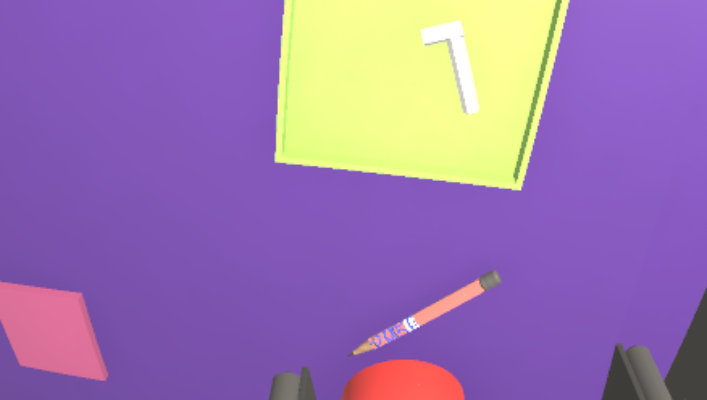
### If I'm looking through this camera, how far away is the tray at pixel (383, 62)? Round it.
27 centimetres

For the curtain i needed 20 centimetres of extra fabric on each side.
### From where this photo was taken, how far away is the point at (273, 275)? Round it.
35 centimetres

